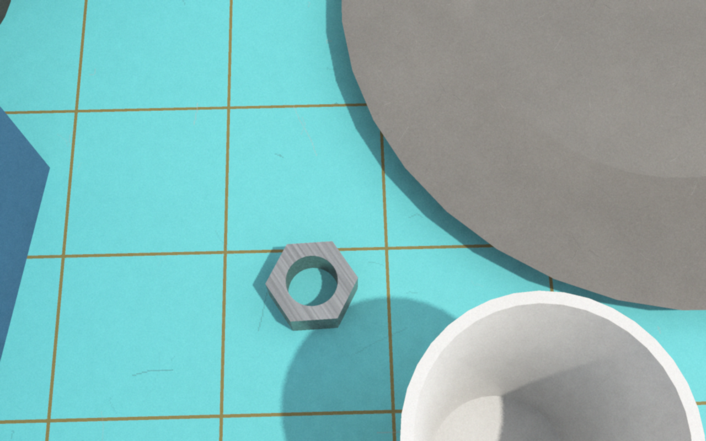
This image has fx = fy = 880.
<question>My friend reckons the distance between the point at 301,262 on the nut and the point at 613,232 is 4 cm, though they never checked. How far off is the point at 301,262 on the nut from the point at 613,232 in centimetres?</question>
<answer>10 cm</answer>
